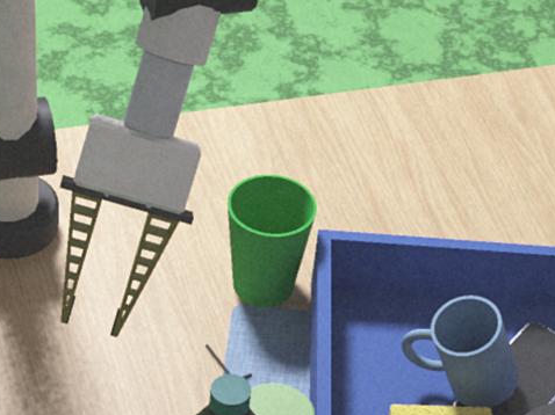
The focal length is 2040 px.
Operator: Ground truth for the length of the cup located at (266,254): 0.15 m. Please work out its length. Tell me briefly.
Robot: 0.15 m.
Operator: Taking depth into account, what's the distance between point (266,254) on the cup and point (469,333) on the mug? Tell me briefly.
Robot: 0.24 m
